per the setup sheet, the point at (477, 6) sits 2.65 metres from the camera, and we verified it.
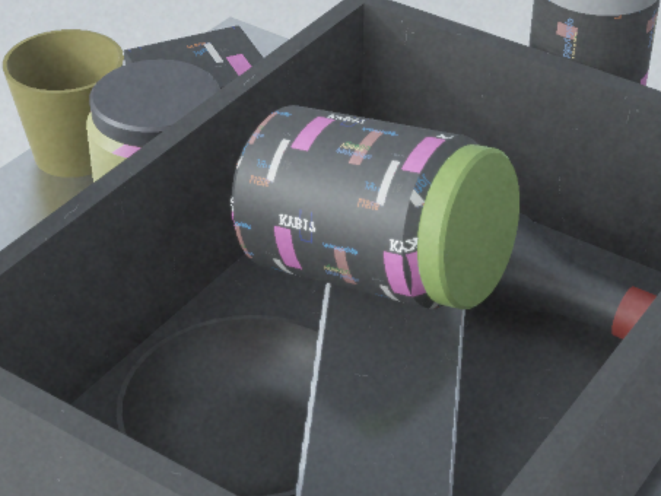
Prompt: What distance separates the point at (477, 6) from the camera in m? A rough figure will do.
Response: 2.65 metres

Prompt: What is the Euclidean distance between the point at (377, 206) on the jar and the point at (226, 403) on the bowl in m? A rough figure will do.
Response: 0.17 metres

